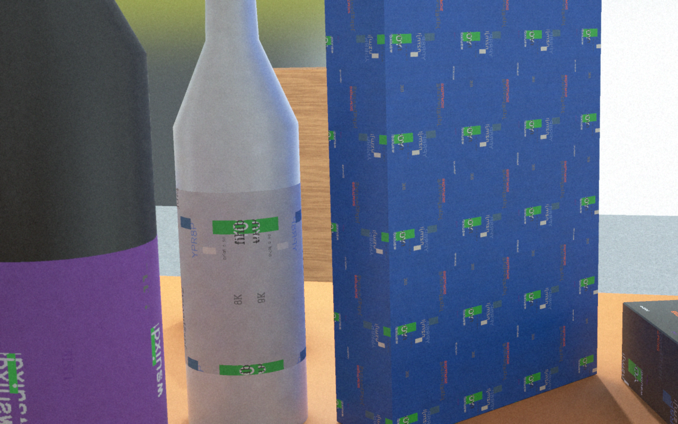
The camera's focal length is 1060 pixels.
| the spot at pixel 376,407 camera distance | 629 mm. |
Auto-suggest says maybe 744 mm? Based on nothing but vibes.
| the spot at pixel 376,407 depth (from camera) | 629 mm. |
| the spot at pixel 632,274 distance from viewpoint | 3714 mm. |
